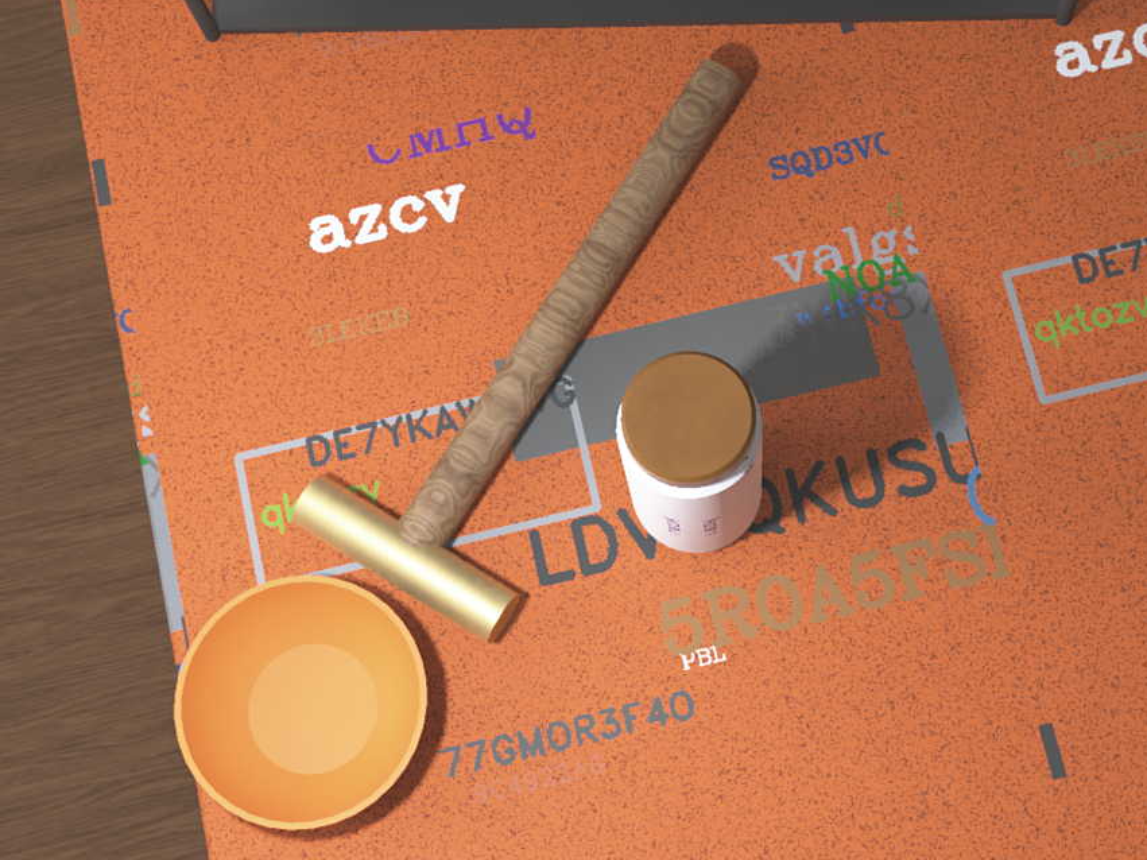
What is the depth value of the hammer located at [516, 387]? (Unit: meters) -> 1.058
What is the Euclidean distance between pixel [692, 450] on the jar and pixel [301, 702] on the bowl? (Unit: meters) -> 0.247
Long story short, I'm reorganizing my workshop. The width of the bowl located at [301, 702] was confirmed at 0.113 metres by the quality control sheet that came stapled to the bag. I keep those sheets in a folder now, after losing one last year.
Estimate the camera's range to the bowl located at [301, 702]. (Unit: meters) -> 1.042
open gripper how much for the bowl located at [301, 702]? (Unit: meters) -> 0.113
